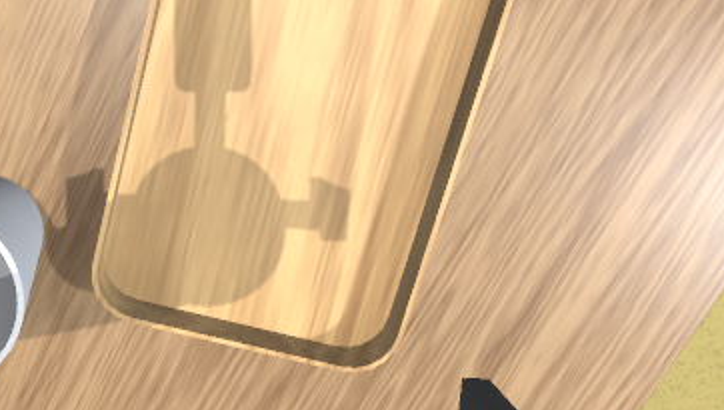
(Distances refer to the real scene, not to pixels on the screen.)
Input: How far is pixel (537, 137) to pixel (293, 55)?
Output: ~14.1 centimetres
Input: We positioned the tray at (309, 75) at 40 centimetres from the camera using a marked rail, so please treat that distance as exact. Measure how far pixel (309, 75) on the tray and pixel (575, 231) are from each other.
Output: ~16.9 centimetres
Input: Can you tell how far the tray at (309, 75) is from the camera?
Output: 40 centimetres
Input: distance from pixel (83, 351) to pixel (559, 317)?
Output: ~26.6 centimetres
